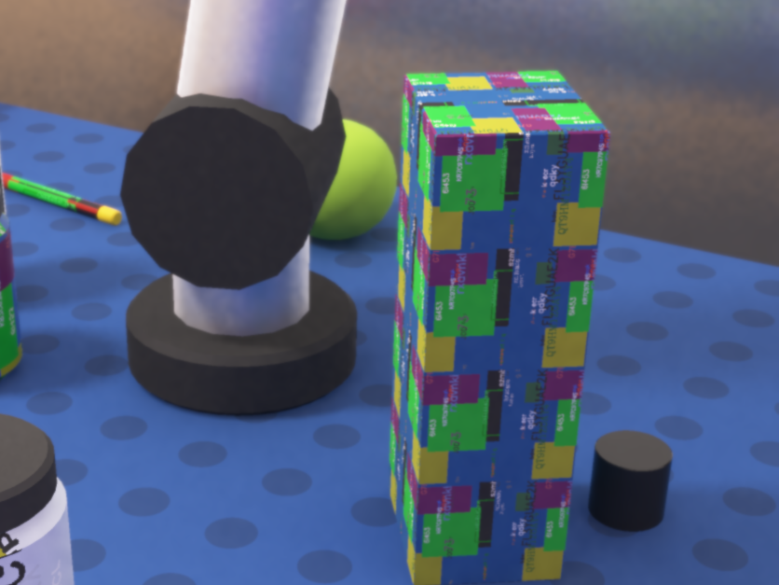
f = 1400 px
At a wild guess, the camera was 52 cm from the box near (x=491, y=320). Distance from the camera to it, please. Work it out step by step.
Actual span ≈ 21.4 cm
Edge pixels: (488, 582), (508, 72)
Span in pixels = √((508 - 488)² + (582 - 72)²) = 510 px
Depth = focal length × actual span / span in pixels = 1400 × 21.4 / 510 = 58.7 cm
